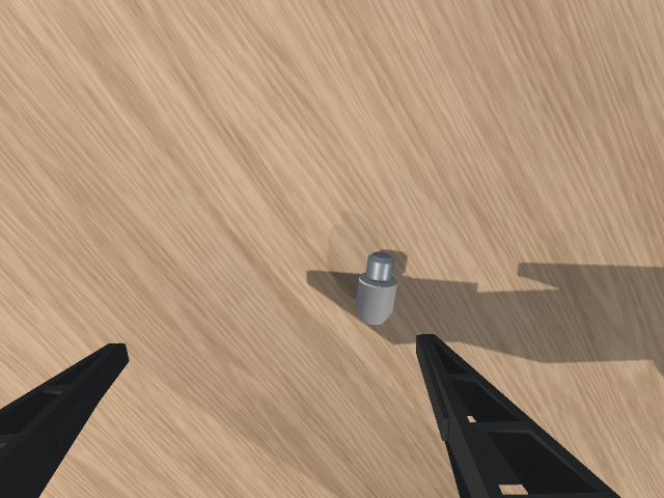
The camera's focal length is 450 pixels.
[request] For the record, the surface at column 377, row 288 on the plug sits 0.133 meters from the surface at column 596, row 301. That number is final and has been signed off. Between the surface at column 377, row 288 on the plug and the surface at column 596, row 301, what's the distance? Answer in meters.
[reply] Straight line: 0.133 meters.
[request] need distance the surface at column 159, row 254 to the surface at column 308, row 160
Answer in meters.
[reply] 0.098 meters
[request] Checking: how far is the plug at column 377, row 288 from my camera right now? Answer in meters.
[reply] That's 0.235 meters.
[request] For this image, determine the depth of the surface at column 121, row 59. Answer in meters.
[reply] It's 0.216 meters away.
